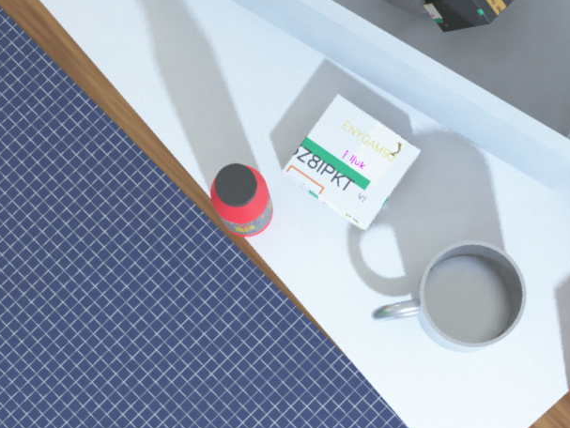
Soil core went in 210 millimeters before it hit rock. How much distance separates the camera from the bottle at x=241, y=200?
~1052 millimeters
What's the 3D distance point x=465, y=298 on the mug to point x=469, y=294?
~4 millimeters
